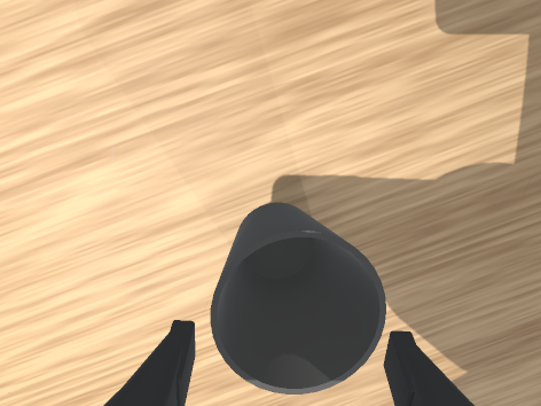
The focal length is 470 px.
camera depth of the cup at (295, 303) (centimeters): 28.5
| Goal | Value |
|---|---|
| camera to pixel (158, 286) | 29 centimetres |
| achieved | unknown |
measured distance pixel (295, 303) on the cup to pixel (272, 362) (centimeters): 5.9
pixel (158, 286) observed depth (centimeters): 31.7
